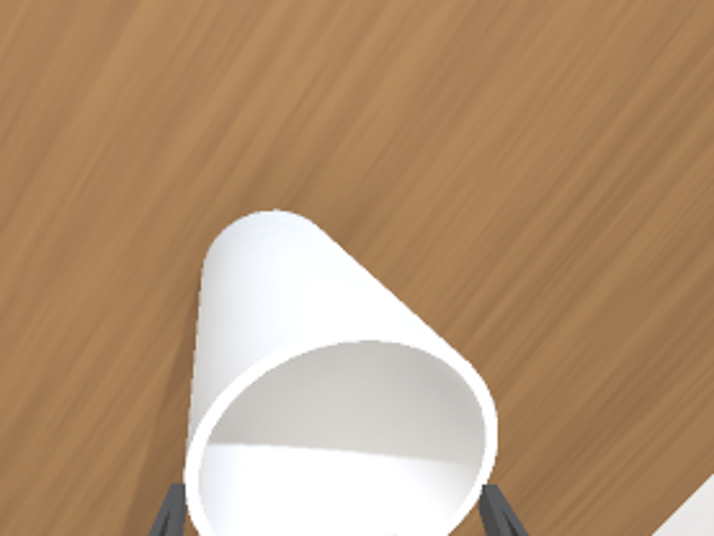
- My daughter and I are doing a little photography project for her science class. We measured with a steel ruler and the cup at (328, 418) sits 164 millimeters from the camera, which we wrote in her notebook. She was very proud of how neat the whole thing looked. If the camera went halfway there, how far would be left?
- 82 millimeters.
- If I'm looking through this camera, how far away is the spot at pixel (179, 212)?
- 175 millimeters.
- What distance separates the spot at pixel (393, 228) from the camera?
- 196 millimeters.
